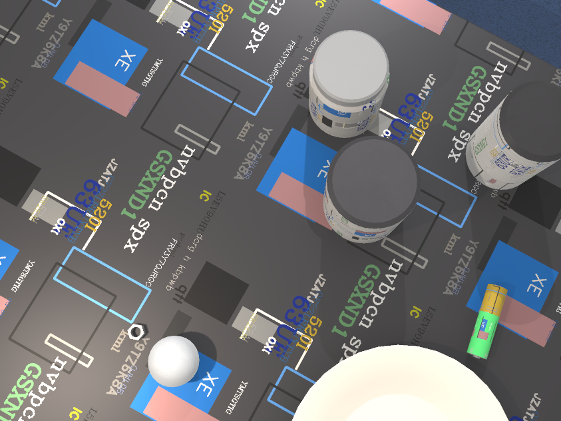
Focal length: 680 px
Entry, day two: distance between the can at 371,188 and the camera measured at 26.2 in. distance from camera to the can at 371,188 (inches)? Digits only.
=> 26.2
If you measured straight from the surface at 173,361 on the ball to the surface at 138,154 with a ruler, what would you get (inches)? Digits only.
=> 9.8
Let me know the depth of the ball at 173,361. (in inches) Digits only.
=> 28.8
